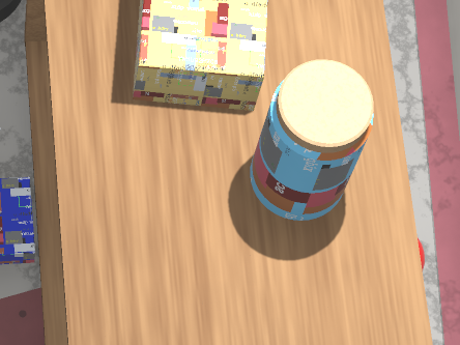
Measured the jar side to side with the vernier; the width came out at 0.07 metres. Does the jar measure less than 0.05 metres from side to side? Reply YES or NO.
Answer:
NO
